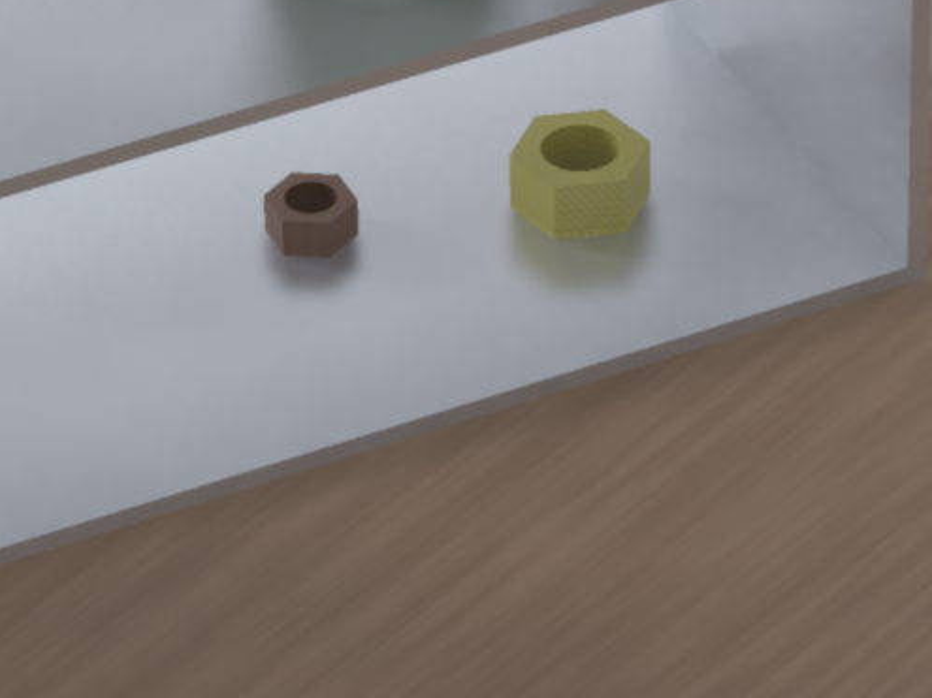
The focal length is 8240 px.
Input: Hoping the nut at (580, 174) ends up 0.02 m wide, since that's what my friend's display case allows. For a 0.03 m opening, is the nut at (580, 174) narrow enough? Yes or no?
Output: No
